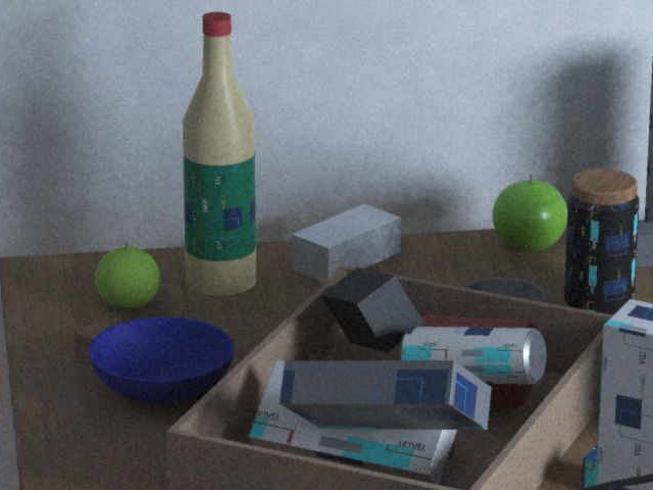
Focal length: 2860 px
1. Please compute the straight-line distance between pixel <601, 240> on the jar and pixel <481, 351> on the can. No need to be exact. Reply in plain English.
Straight-line distance, pixel <601, 240> on the jar to pixel <481, 351> on the can: 1 ft.
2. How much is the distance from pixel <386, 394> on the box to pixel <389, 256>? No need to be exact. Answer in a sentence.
A string stretched from pixel <386, 394> on the box to pixel <389, 256> would measure 2 ft.
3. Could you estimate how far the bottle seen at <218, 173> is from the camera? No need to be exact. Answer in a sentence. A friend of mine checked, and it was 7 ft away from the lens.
The bottle seen at <218, 173> is at a depth of 7 ft.
